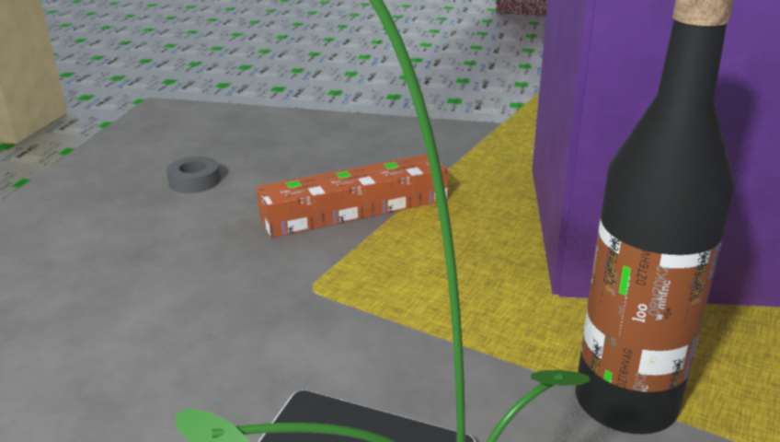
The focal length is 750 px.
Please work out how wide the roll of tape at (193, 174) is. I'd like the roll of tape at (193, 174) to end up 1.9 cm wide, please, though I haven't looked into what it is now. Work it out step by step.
Distance from the camera ≈ 86.2 cm
Endpoints: (168, 178), (219, 170)
Apparent span = √((219 - 168)² + (178 - 170)²) = 52 px
True span = distance from the camera × apparent span / focal length = 86.2 × 52 / 750 = 6.0 cm
